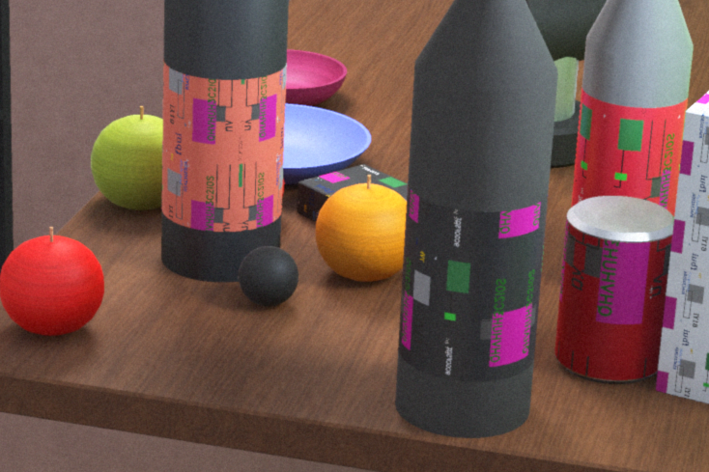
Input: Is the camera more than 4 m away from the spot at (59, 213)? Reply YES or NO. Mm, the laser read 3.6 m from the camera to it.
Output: NO.
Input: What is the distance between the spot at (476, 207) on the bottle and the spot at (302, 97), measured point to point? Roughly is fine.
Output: 0.6 m.
